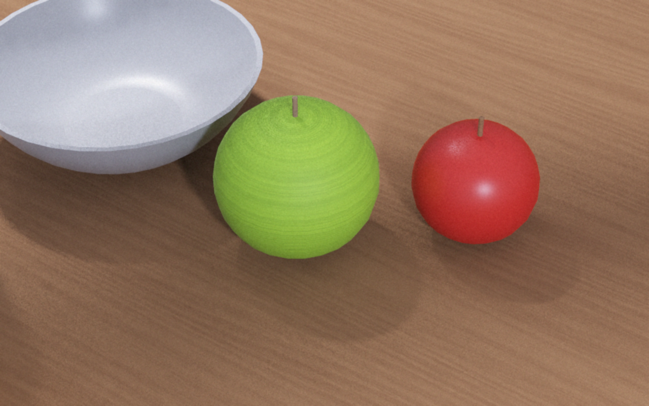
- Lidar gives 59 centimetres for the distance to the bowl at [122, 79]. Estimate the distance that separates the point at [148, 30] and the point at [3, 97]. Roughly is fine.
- Approximately 8 centimetres
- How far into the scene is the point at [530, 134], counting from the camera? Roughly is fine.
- Approximately 56 centimetres
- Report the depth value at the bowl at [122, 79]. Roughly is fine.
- 59 centimetres
